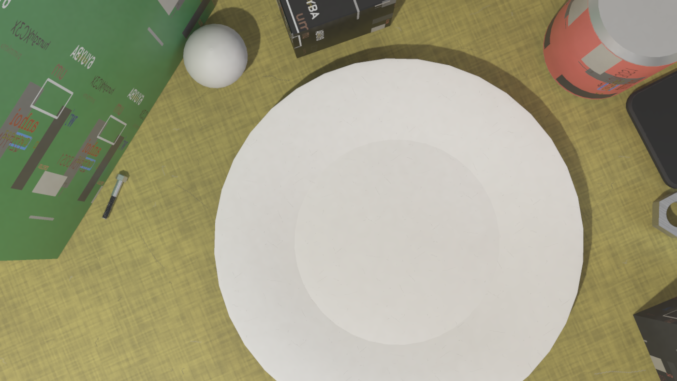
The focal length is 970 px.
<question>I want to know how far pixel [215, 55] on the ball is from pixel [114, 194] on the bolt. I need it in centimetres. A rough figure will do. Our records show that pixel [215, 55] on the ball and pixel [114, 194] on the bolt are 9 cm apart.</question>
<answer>9 cm</answer>
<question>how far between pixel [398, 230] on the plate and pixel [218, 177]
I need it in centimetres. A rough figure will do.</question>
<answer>10 cm</answer>
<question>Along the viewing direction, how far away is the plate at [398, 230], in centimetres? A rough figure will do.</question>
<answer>50 cm</answer>
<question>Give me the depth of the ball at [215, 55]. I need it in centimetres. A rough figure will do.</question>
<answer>47 cm</answer>
